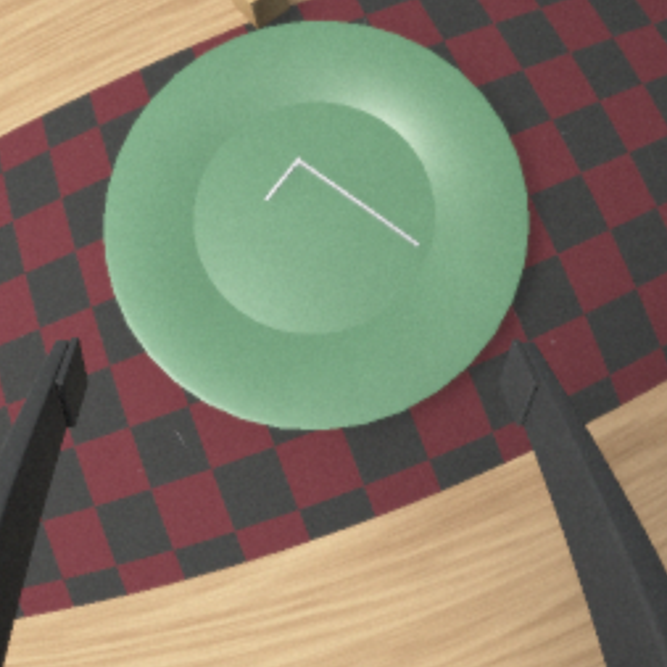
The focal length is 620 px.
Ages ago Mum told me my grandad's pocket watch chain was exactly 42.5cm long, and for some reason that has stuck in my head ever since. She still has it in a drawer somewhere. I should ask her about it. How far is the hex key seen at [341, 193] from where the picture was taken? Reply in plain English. Roughly 34.6cm from the viewpoint.
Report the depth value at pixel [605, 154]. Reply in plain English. Estimated at 34.8cm.
